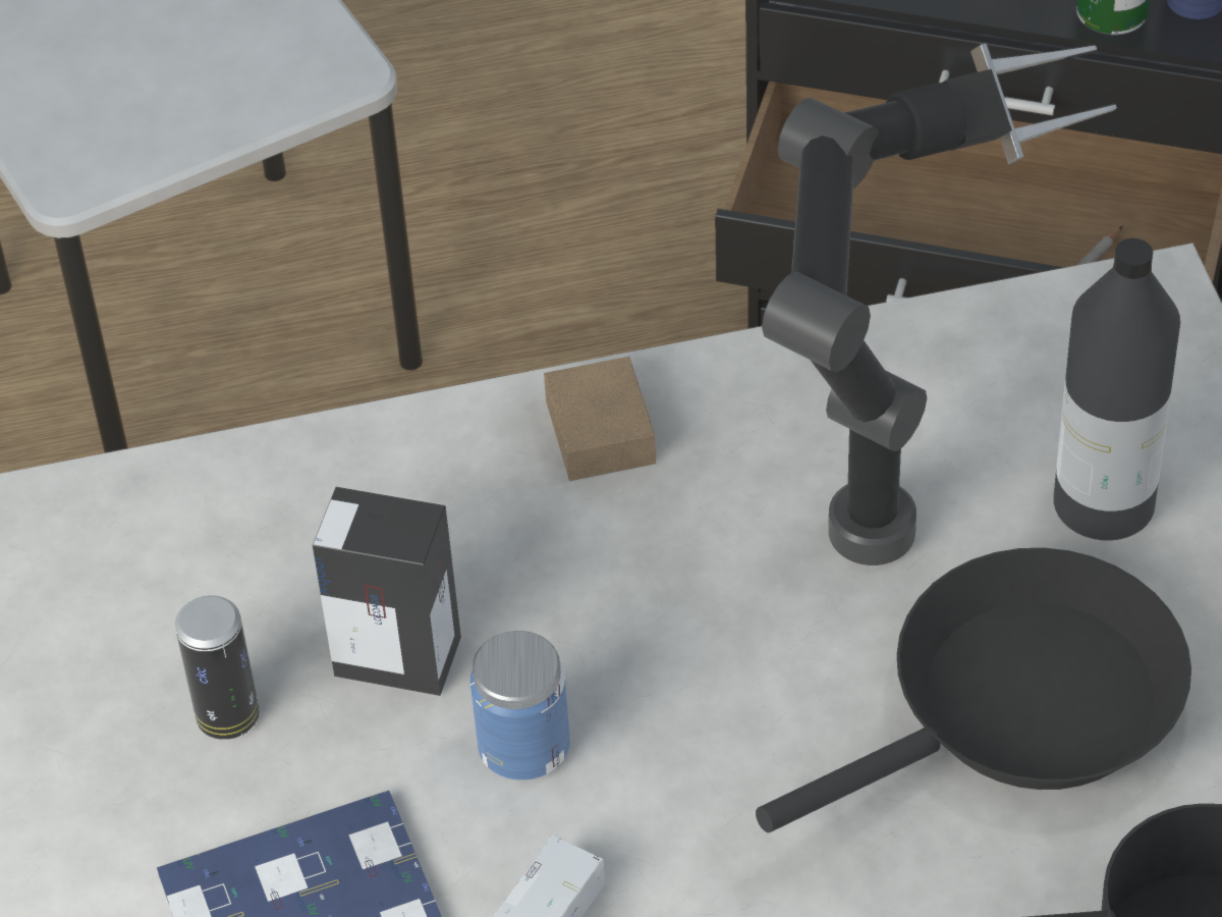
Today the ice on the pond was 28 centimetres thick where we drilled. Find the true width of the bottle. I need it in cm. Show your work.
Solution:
Depth ≈ 271.4 cm
Opposite edges: (1065, 383), (1170, 394)
Size in the image = √((1170 - 1065)² + (394 - 383)²) = 106 px
Focal length ≈ 3290 px
Physical size = depth · size in the image / focal length = 271.4 · 106 / 3290 = 8.7 cm
